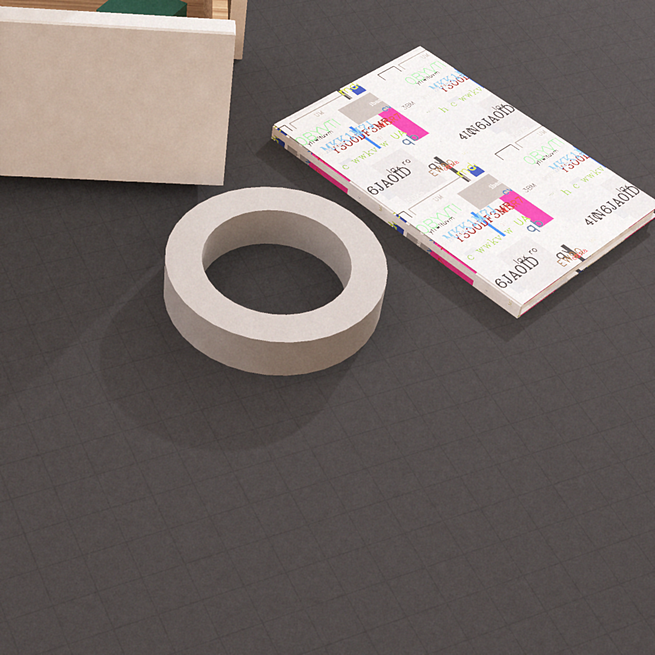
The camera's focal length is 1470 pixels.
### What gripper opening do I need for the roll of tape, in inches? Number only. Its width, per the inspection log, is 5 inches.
5

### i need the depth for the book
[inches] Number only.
38

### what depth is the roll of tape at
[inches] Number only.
32

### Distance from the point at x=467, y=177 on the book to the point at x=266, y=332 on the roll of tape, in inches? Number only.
8

